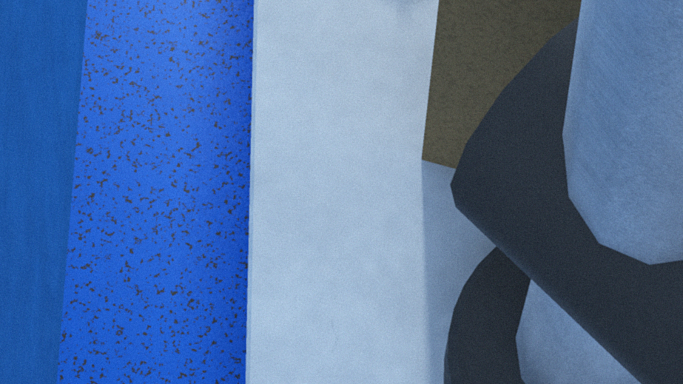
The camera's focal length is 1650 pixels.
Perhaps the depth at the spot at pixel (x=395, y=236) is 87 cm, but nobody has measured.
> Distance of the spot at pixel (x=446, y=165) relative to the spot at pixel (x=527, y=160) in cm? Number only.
23
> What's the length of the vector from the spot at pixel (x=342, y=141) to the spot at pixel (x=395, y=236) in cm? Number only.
5.7
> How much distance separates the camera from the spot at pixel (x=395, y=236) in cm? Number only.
77.4
